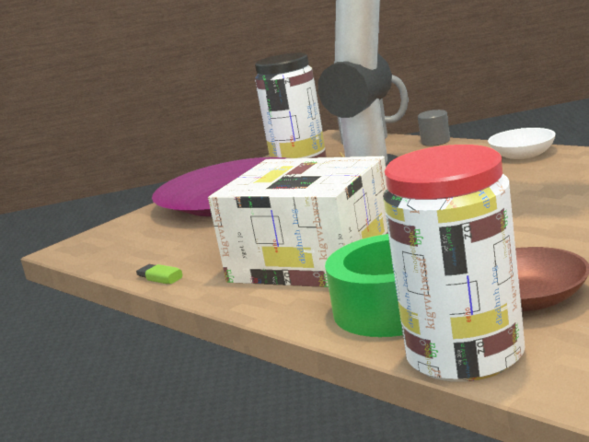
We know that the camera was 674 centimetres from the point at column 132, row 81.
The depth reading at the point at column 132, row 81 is 674 centimetres.
